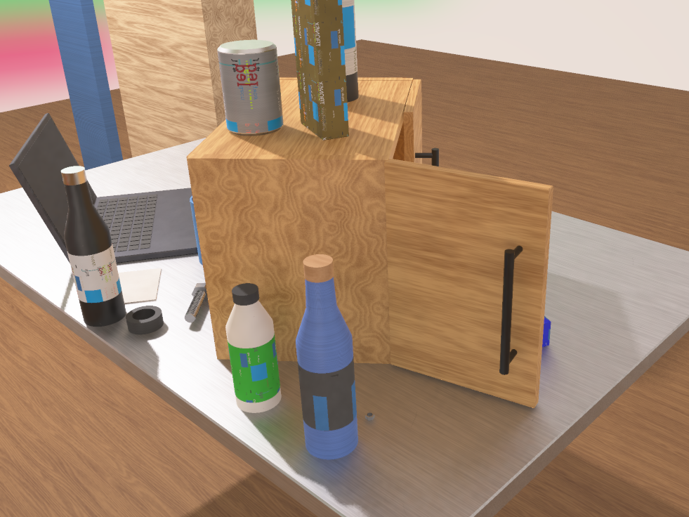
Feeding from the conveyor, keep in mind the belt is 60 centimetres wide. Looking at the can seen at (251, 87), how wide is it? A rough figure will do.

~7 centimetres.

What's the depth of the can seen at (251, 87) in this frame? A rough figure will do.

~93 centimetres.

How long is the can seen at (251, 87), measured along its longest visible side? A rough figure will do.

~12 centimetres.

